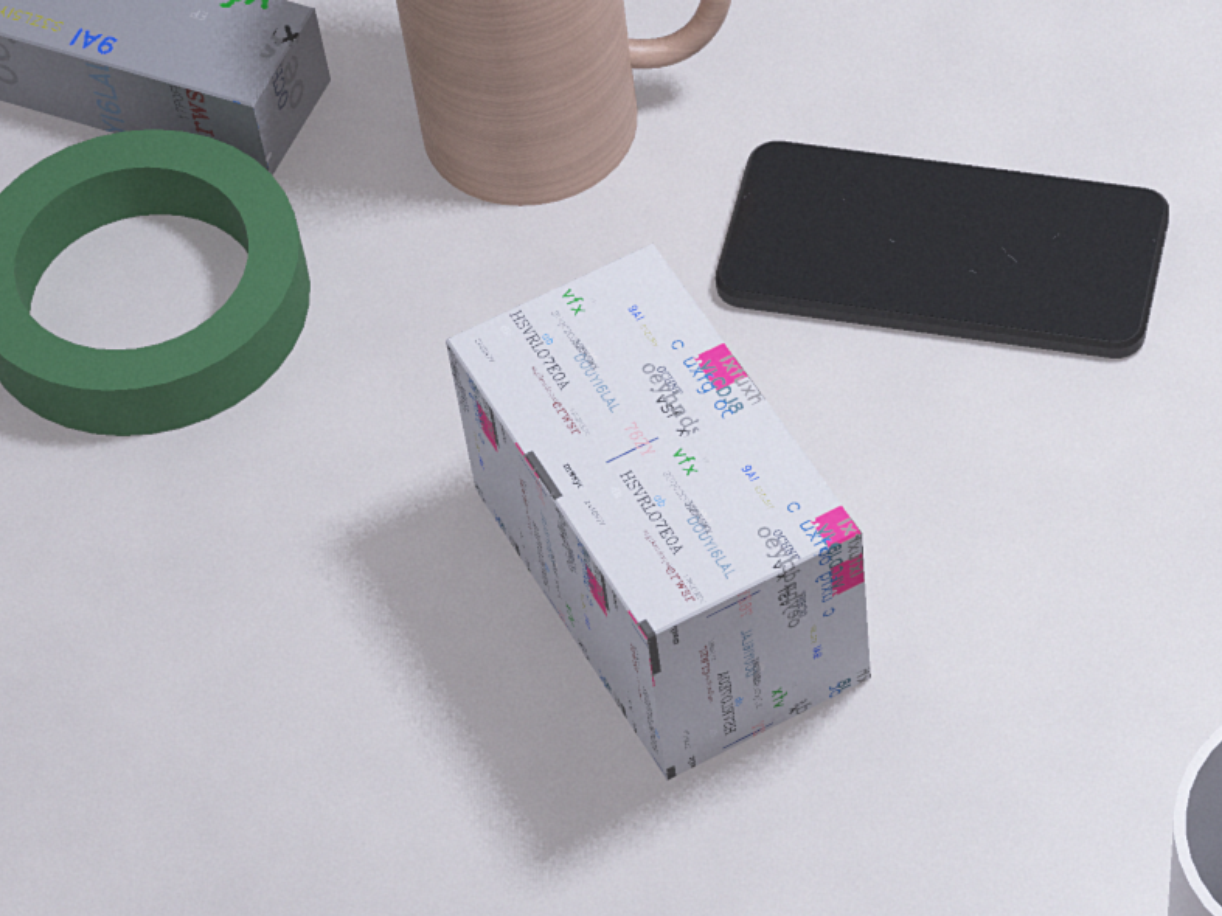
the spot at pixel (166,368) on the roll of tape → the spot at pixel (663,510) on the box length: 20 cm
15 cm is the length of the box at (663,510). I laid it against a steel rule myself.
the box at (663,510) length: 15 cm
